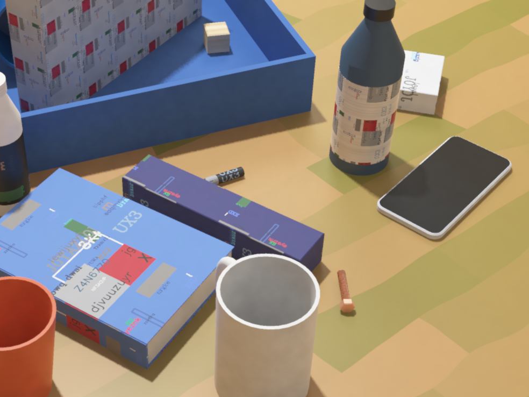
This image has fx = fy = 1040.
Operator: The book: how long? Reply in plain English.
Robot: Along its longest axis, the book measures 21.4 centimeters.
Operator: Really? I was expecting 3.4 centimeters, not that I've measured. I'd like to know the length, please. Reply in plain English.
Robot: The overall length of the book works out to 21.4 centimeters.
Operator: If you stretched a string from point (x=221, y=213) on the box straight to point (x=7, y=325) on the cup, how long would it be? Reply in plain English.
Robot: The segment joining point (x=221, y=213) on the box and point (x=7, y=325) on the cup has a length of 24.2 centimeters.
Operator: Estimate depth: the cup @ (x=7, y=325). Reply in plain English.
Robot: The camera is separated from the cup @ (x=7, y=325) by 89.7 centimeters.
